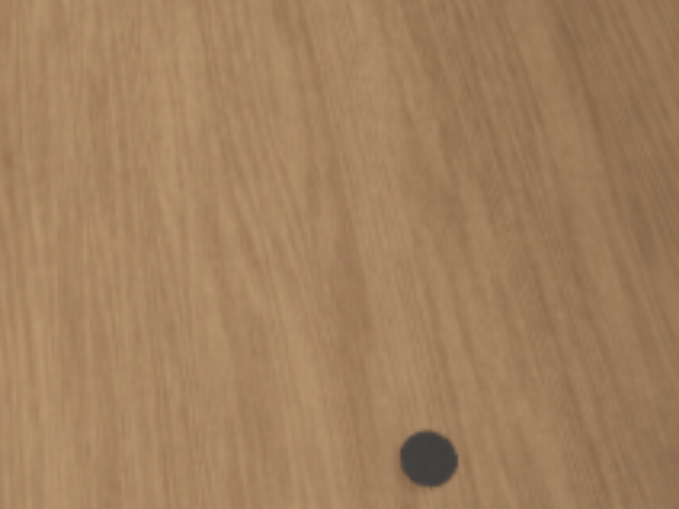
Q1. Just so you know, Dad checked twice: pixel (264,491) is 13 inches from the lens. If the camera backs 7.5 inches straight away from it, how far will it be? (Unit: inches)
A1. 20.5 inches

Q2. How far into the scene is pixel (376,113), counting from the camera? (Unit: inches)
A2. 16.3 inches

